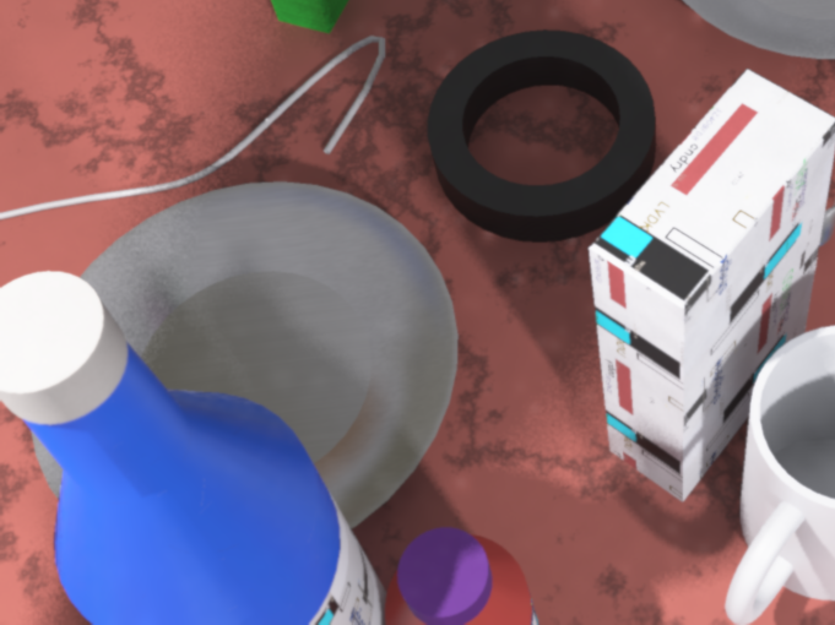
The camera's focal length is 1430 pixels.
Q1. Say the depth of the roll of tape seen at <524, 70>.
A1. 71 cm

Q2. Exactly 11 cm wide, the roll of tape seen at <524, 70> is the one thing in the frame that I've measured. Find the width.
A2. 11 cm

